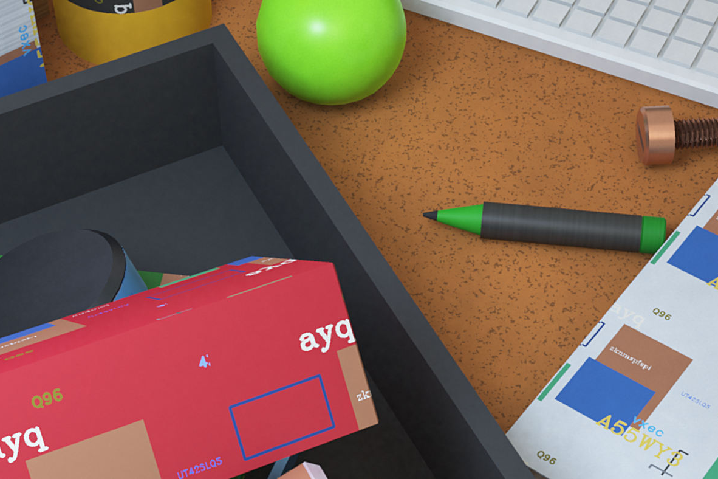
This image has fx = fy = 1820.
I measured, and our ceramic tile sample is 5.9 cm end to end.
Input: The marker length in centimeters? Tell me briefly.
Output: The longest visible dimension of the marker is 12.1 cm.
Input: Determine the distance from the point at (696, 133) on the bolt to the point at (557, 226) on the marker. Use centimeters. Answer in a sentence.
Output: As the crow flies, the point at (696, 133) on the bolt to the point at (557, 226) on the marker is 9.7 cm.
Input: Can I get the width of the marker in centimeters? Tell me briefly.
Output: In reality, the marker is 1.8 cm wide.
